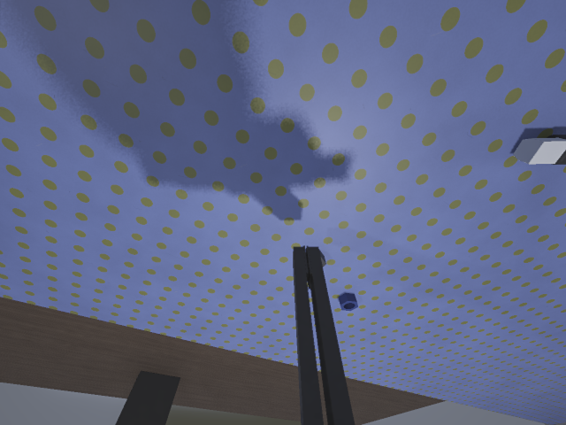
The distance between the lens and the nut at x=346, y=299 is 22.9 centimeters.
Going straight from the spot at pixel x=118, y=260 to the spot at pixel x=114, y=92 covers 15.6 centimeters.
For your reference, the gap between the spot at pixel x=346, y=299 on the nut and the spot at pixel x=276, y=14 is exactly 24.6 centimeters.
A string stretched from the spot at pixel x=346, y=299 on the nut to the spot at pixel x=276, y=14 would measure 24.6 centimeters.
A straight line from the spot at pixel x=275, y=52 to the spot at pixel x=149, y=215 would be 15.2 centimeters long.
